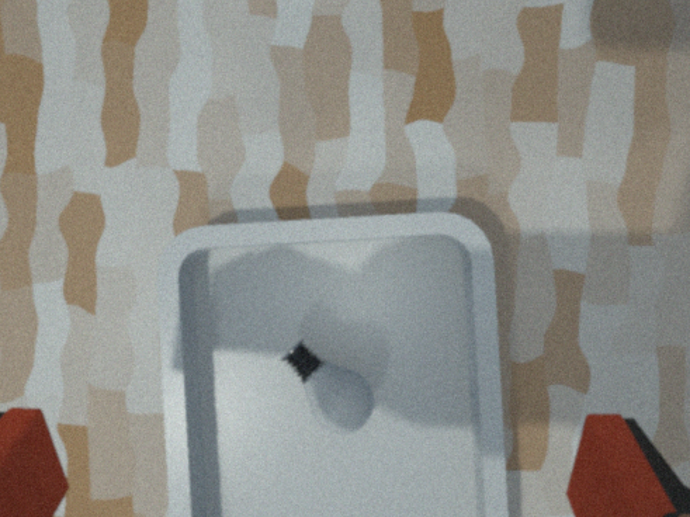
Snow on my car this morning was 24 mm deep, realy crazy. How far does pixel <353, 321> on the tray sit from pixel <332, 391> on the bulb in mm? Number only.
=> 32
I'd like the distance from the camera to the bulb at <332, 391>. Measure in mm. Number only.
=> 194
